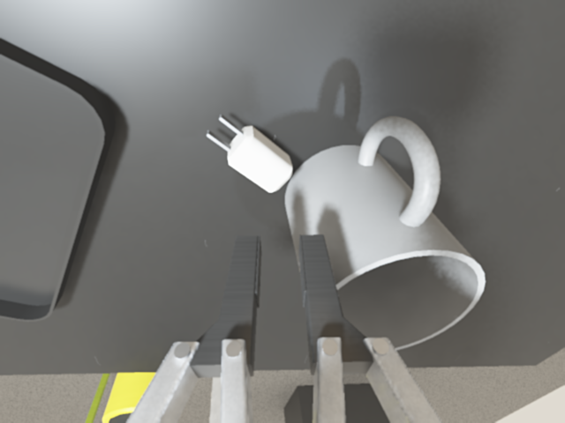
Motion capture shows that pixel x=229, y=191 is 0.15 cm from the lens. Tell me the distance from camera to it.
About 20.9 cm, going by the photo. Is 0.15 cm a typo?
